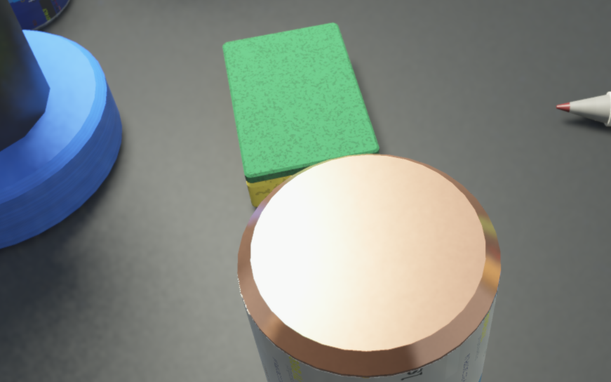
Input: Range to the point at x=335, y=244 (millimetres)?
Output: 188mm.
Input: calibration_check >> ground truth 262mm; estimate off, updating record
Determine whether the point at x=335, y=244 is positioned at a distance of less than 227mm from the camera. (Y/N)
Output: N
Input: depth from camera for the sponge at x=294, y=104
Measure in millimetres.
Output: It's 500mm away.
